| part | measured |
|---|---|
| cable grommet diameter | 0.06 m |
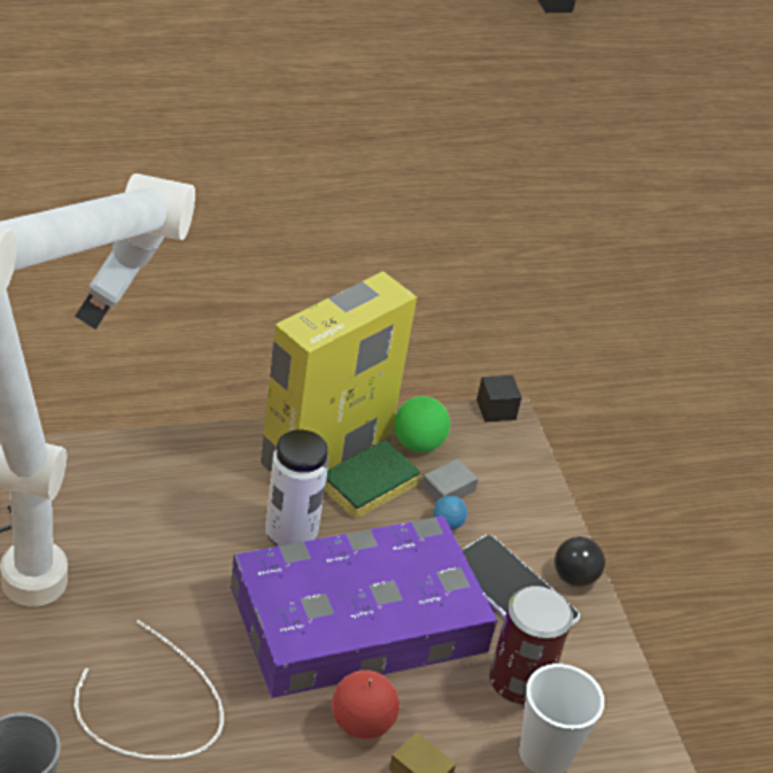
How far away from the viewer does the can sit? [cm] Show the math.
Real span ≈ 6.3 cm
Edges: (500, 635), (559, 655)
Apparent span = √((559 − 500)² + (655 − 635)²) = 62 px
Focal length ≈ 1560 px
Depth = focal length × real span ÷ apparent span = 1560 × 6.3 ÷ 62 = 158.5 cm
